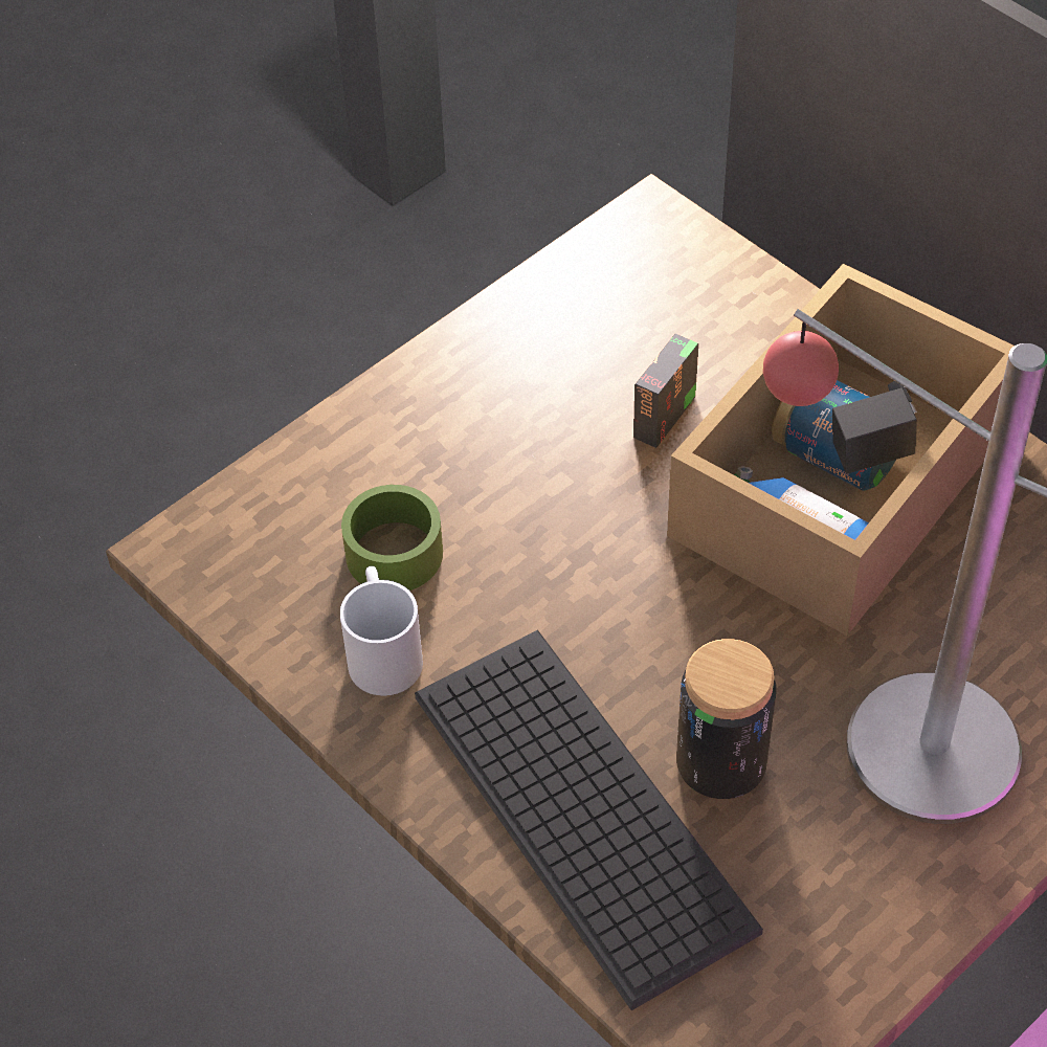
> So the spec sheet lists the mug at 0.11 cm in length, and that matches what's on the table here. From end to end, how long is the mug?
It looks closer to 0.11 metres, so I'd double-check that 0.11 cm.
